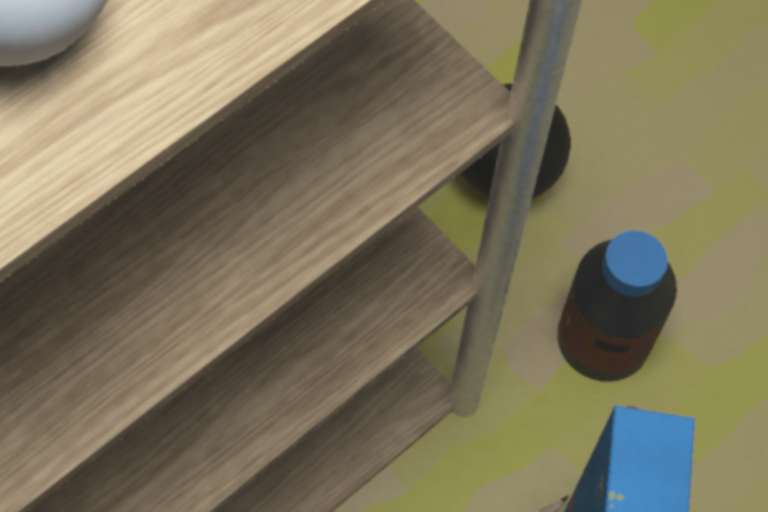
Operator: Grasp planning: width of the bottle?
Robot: 1.9 inches.
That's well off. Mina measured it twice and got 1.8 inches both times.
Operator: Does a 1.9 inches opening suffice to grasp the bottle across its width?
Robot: Yes.
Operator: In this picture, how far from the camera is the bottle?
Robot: 29.9 inches.
